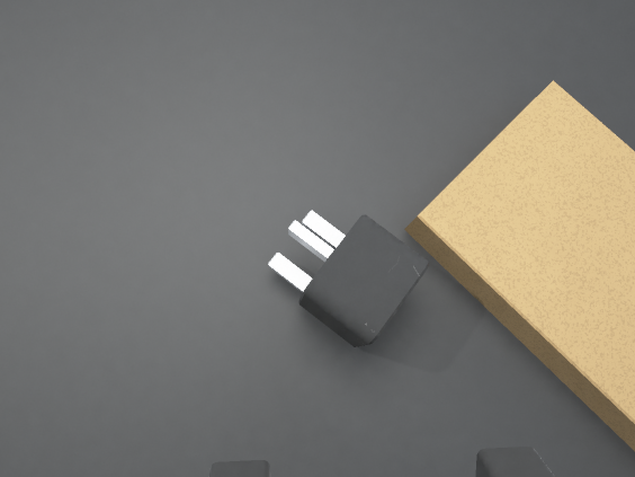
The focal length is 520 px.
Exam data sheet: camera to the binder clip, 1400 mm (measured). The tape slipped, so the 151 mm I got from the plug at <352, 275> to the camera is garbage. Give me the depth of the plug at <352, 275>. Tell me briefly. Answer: Estimated at 175 mm.
